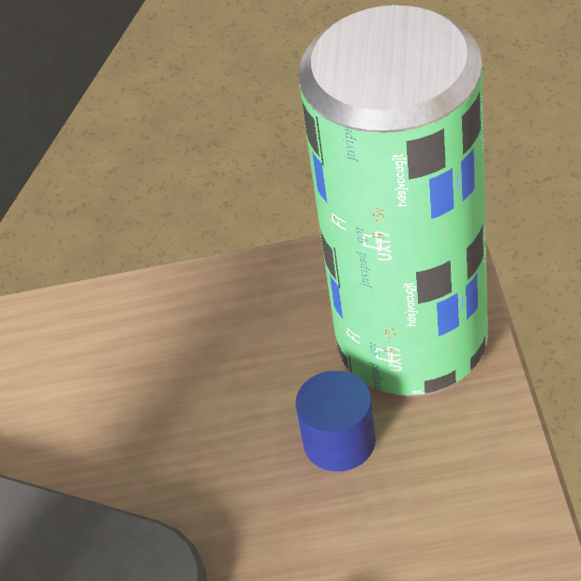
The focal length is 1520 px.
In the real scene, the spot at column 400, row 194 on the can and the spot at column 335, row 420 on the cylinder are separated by 3 inches, point to point.
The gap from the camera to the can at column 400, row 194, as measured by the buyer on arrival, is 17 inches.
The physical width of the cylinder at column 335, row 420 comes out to 1 inch.
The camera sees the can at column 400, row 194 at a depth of 17 inches.
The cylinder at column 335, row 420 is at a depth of 19 inches.
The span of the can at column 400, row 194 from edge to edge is 2 inches.
